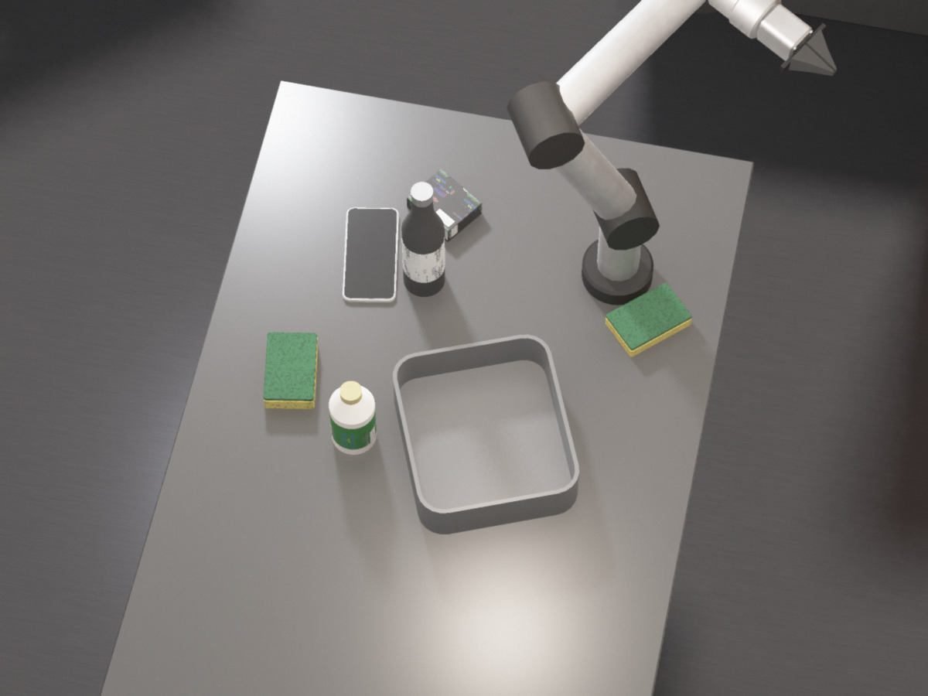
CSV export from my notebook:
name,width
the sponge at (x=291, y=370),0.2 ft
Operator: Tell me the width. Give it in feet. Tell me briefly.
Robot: 0.2 ft, going by the figure you gave.
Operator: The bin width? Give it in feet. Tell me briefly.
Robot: 0.7 ft
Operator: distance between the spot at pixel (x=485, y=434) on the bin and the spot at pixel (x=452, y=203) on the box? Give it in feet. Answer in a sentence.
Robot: It comes to 1 ft.
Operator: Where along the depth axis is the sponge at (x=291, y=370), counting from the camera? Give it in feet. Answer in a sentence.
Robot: That's 11.4 ft.
